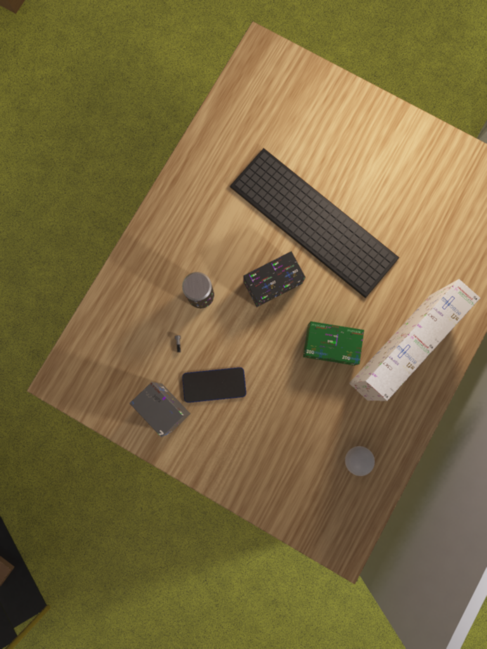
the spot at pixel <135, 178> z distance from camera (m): 2.33
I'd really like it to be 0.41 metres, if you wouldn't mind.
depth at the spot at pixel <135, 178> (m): 2.33
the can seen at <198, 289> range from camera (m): 1.3
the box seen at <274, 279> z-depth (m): 1.34
